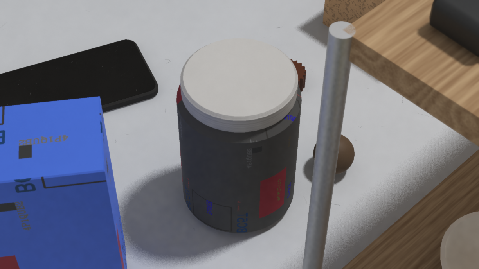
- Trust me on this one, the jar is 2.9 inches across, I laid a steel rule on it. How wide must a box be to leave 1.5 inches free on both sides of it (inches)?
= 5.9
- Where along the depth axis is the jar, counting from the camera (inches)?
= 19.5
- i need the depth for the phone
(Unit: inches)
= 25.8
